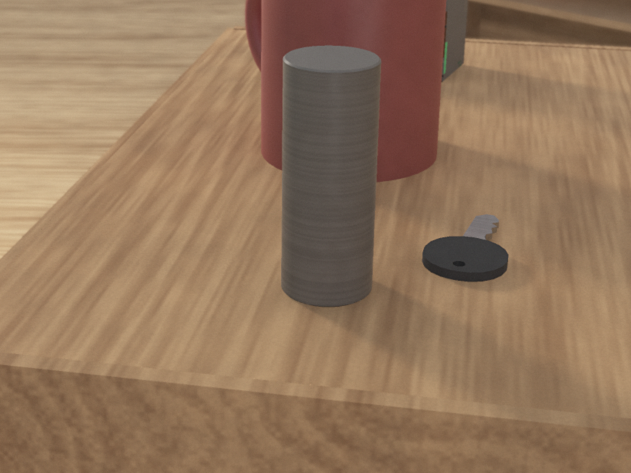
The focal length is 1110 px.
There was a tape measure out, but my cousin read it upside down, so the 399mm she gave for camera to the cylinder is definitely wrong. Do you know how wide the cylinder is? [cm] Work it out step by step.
Distance from the camera ≈ 31.5 cm
Edges: (282, 176), (375, 176)
Size in the image = 375 - 282 = 93 px
Actual size = distance from the camera * size in the image / focal length = 31.5 * 93 / 1110 = 2.6 cm
